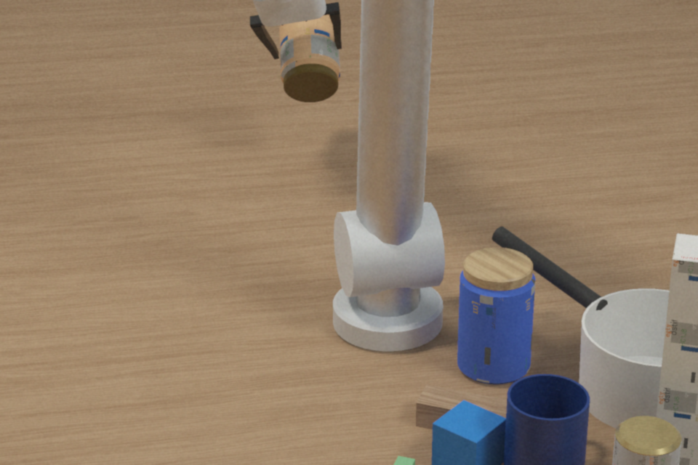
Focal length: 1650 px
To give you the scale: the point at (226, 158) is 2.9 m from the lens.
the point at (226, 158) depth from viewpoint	2.9 m
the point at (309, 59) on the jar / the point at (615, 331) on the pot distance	0.73 m
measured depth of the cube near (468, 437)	2.04 m
